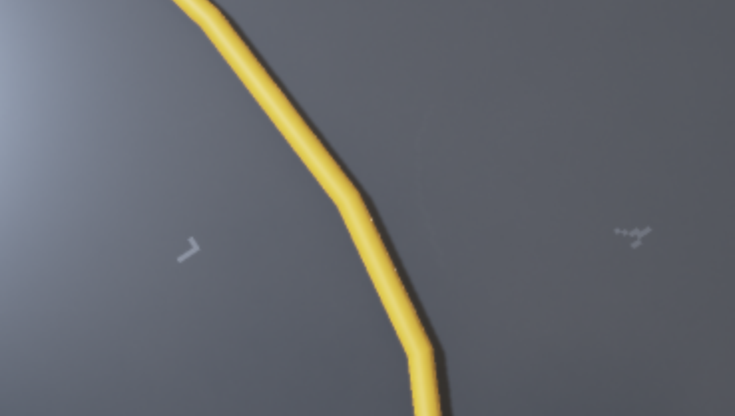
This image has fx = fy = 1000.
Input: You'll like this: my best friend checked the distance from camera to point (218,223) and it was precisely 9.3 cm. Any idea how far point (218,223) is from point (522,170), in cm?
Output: around 2.9 cm
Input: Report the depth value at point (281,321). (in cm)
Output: around 9.3 cm
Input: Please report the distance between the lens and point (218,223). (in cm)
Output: 9.3 cm
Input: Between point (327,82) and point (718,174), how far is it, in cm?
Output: around 3.6 cm
